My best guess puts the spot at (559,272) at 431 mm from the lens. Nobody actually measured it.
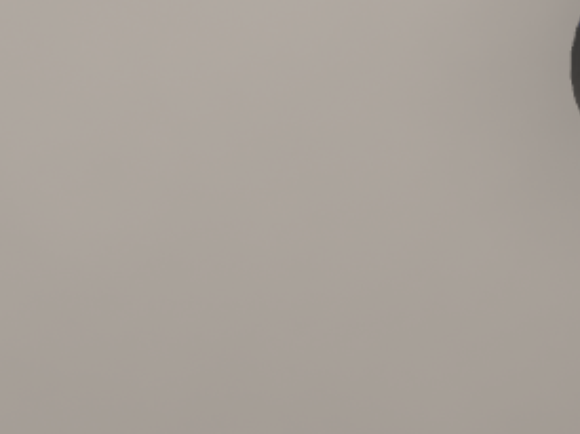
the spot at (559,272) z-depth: 326 mm
